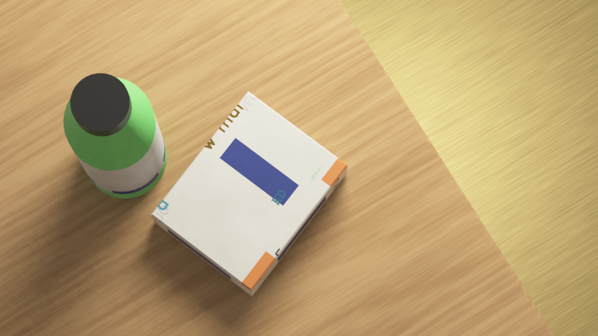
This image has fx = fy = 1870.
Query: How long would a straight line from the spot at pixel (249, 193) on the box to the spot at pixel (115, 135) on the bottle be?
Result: 121 mm.
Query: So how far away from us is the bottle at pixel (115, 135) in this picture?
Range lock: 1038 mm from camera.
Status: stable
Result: 1038 mm.
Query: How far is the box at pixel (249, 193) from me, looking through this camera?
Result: 1143 mm.
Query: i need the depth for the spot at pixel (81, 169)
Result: 1175 mm.
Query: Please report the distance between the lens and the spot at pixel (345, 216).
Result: 1170 mm.
